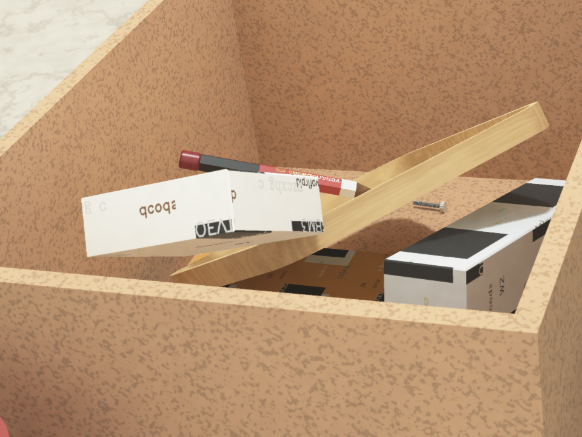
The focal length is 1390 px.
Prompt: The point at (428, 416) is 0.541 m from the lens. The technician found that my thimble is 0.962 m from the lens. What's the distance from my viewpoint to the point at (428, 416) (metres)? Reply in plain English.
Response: Depth: 0.541 m.

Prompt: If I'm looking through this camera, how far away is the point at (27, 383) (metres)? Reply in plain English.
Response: 0.614 m.

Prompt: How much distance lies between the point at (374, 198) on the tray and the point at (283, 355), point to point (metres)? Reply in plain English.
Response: I get 0.154 m.

